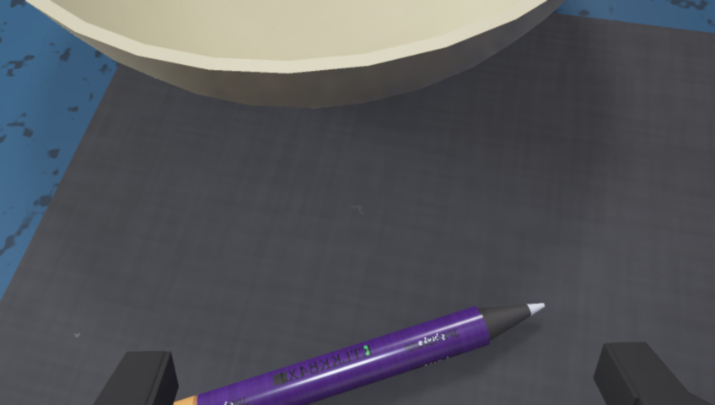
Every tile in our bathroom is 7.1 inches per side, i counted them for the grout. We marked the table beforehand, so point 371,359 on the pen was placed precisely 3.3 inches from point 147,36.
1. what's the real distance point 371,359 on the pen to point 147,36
3.3 inches
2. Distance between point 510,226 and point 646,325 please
1.2 inches
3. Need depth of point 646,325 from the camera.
4.2 inches
